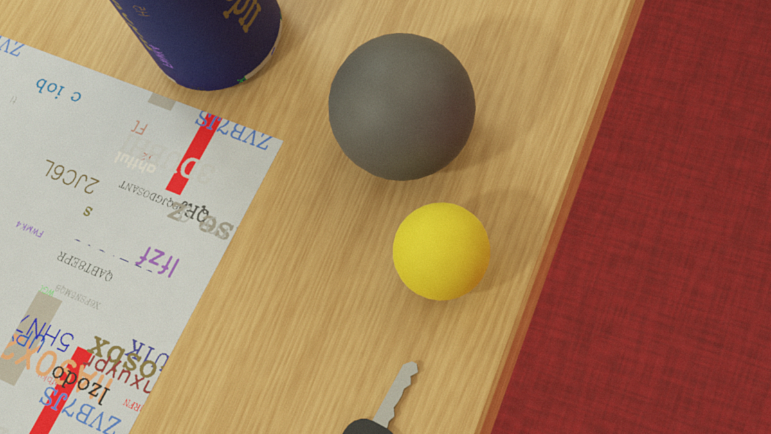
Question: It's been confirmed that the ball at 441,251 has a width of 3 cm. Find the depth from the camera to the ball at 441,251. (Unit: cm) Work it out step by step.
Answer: Physical span ≈ 3.0 cm (as stated)
Edge pixels: (398, 273), (484, 230)
Span in pixels = √((484 - 398)² + (273 - 230)²) = 96 px
Focal length ≈ 1210 px
Depth = focal length · physical span / span in pixels = 1210 · 3.0 / 96 = 37.8 cm
